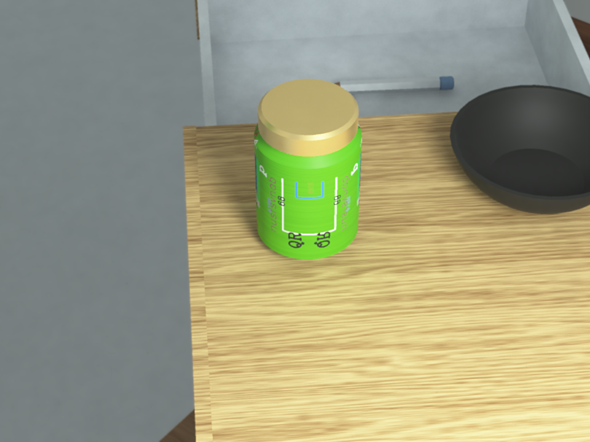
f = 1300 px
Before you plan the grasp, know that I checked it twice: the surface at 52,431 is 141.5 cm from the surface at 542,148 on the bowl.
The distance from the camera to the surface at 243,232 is 67.3 cm.
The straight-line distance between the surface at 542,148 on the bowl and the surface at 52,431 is 141.5 cm.
